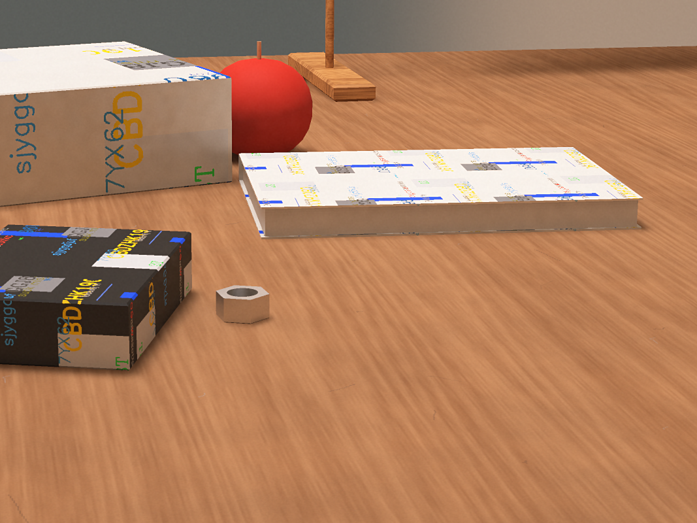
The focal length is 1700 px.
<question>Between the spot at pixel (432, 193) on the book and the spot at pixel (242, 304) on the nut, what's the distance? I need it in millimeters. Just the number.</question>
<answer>189</answer>
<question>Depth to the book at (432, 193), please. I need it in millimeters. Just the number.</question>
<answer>842</answer>
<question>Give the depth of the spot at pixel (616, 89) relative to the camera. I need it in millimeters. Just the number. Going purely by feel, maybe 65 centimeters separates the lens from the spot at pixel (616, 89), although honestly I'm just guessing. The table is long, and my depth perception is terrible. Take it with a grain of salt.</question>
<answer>1249</answer>
